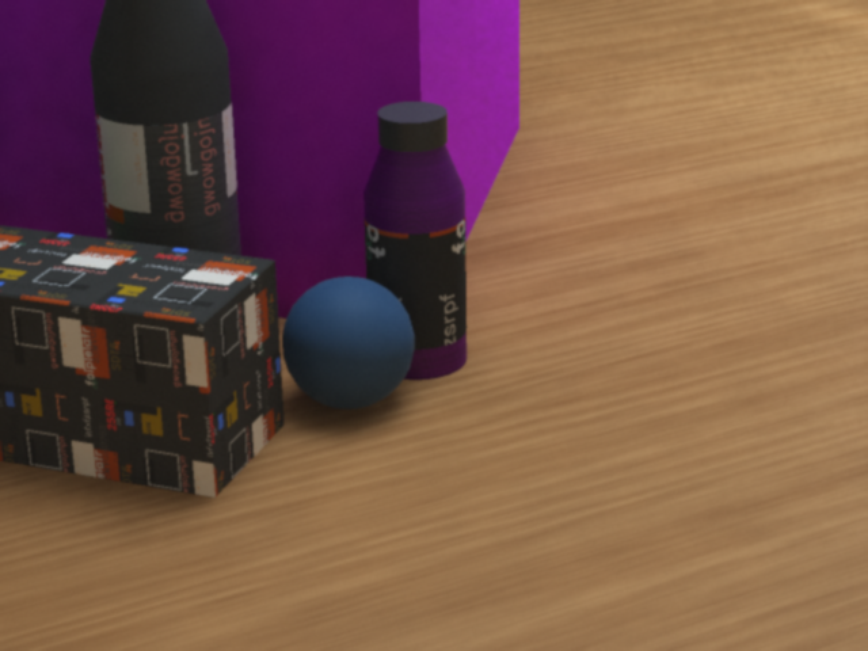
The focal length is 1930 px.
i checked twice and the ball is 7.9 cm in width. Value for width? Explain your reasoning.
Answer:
Actual size = 7.9 cm (given)
There's nothing to calculate: the width is 7.9 cm.
